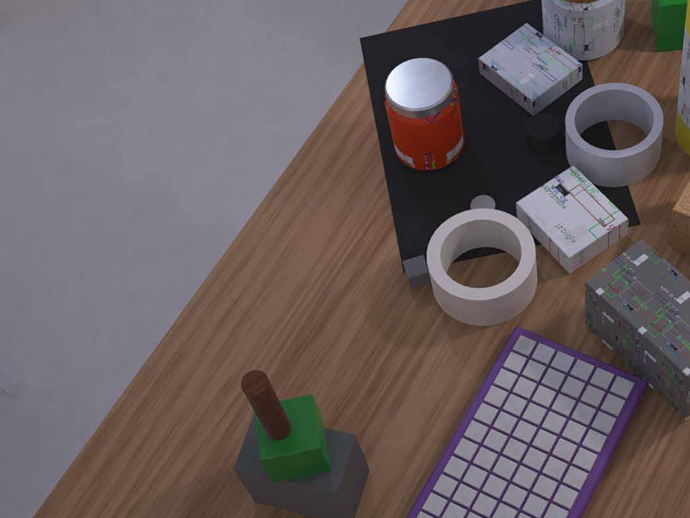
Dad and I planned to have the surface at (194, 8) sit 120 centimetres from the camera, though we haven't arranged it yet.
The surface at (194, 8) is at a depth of 275.9 centimetres.
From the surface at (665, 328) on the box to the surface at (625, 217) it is 15.7 centimetres.
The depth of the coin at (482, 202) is 119.5 centimetres.
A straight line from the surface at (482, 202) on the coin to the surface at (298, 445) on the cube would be 36.5 centimetres long.
